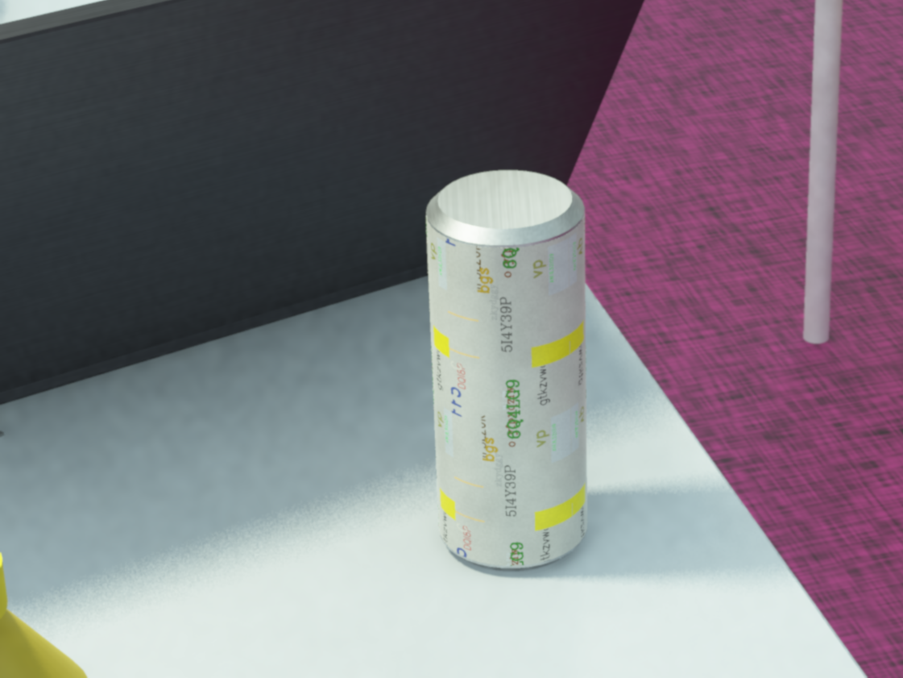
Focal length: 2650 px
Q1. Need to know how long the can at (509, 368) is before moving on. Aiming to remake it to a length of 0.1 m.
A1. roughly 0.14 m

